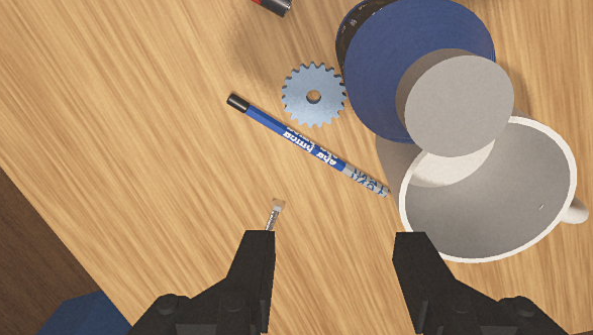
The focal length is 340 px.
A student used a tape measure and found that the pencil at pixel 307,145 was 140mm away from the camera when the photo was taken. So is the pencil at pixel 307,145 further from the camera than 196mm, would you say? No.
